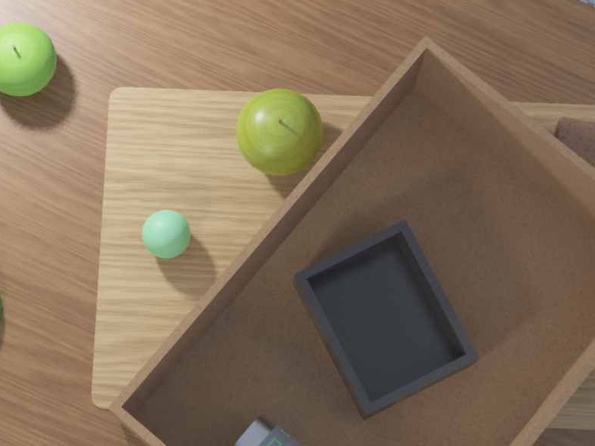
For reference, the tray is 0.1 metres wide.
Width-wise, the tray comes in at 0.1 metres.
